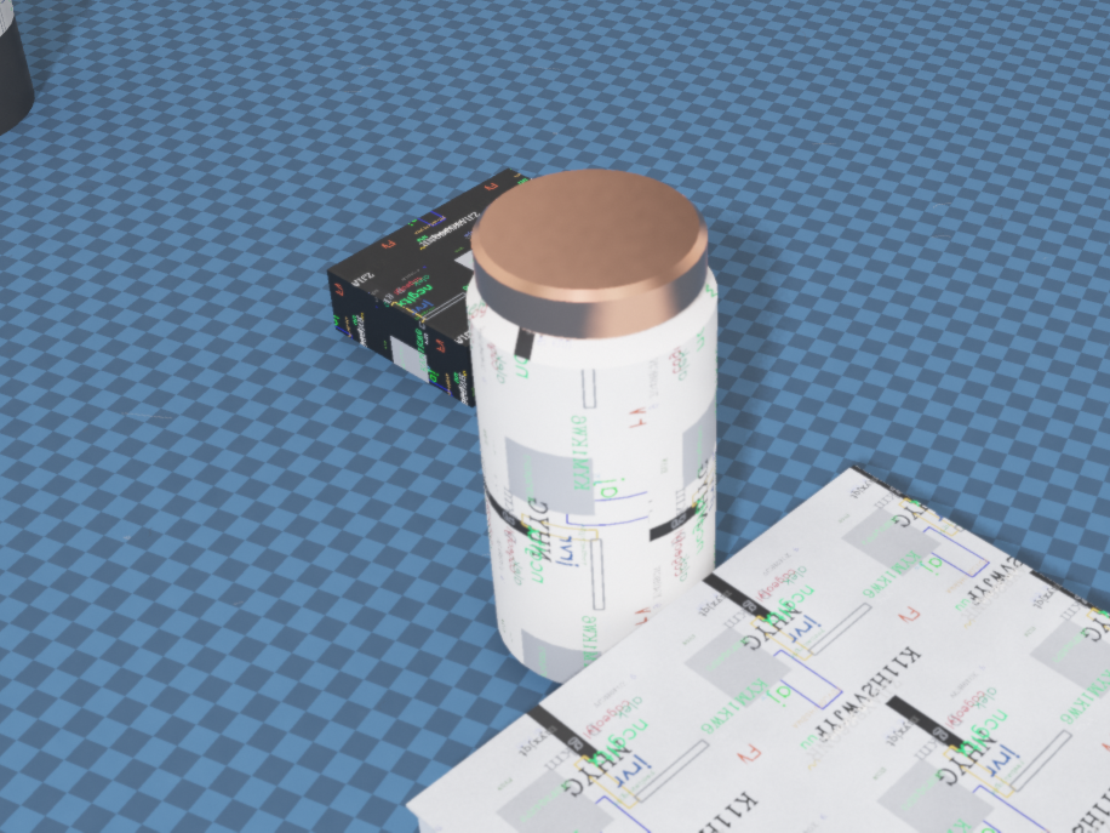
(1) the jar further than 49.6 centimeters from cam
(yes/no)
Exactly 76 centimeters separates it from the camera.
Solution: yes
